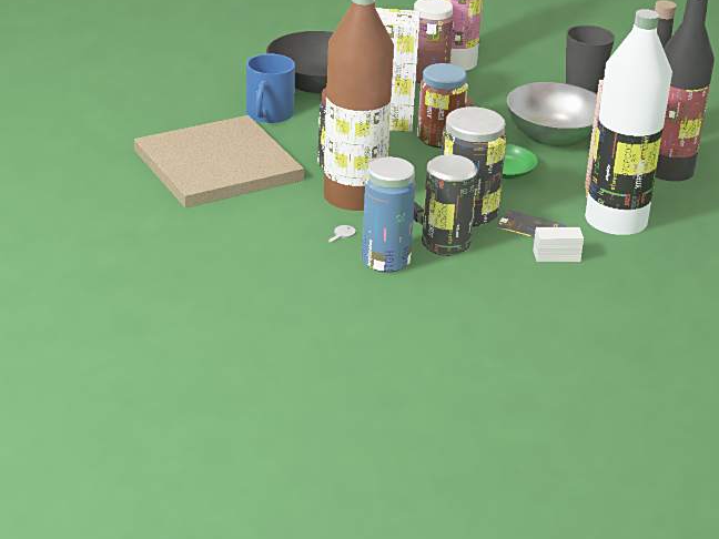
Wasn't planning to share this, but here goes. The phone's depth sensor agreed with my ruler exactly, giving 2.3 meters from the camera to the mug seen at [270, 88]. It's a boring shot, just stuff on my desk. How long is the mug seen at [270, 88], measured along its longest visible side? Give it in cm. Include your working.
Depth = 230.0 cm (your figure)
Endpoints: (270, 54), (270, 122)
Size in pixels = 122 - 54 = 68 px
Focal length ~ 1500 px
True size = depth * size in pixels / focal length = 230.0 * 68 / 1500 = 10.4 cm
